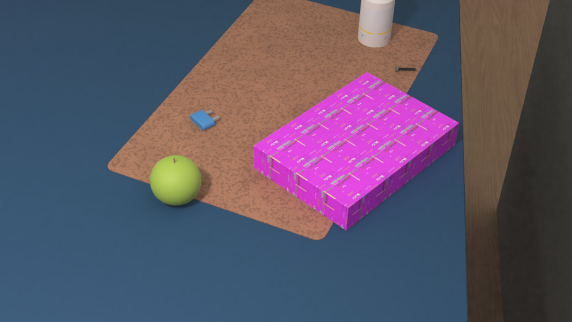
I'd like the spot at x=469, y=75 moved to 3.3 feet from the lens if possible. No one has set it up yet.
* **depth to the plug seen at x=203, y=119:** 5.4 feet
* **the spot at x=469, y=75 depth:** 10 feet
